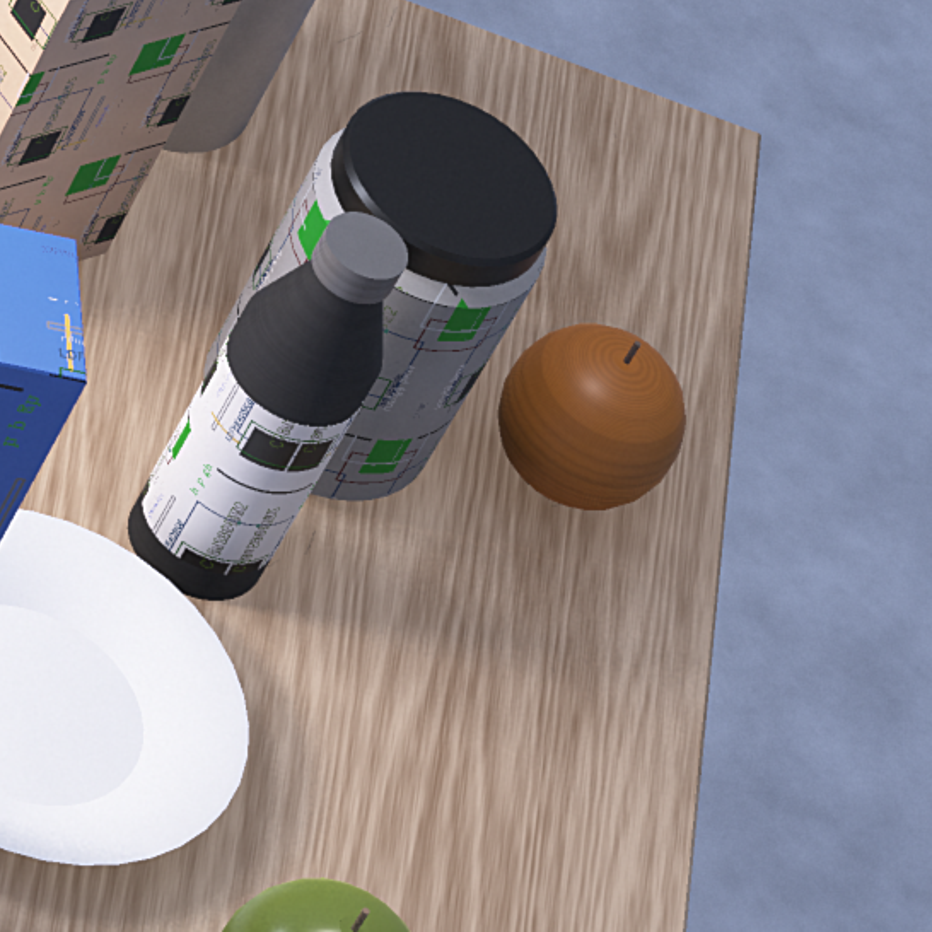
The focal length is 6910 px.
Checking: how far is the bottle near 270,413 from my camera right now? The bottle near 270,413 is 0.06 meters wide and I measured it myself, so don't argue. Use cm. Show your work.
Actual size = 6.0 cm (from the question)
Edges: (212, 366), (341, 441)
Size in pixels = √((341 − 212)² + (441 − 366)²) = 149 px
Depth = focal length × actual size ÷ size in pixels = 6910 × 6.0 ÷ 149 = 278.3 cm
